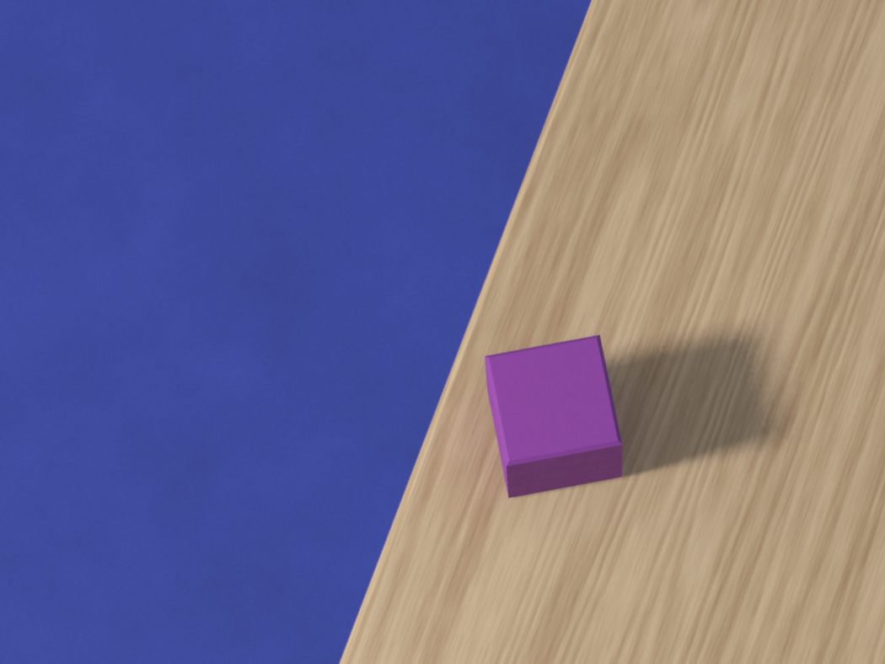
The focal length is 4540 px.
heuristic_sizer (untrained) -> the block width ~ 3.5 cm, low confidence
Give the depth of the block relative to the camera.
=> 117 cm
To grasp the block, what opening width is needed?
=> 3.1 cm
